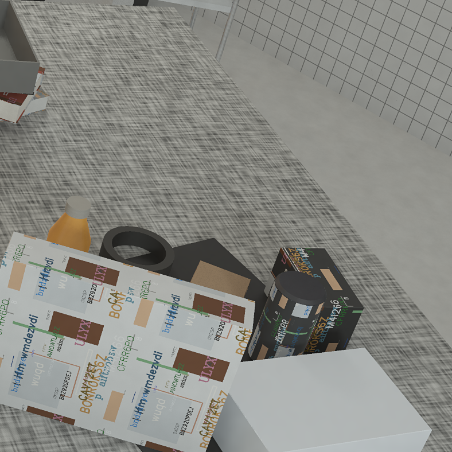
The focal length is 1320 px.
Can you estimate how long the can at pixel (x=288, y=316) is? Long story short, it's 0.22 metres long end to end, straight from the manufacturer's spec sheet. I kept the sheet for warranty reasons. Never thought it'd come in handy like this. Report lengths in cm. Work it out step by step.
Actual size ~ 22.0 cm (as stated)
Answer: 22.0 cm
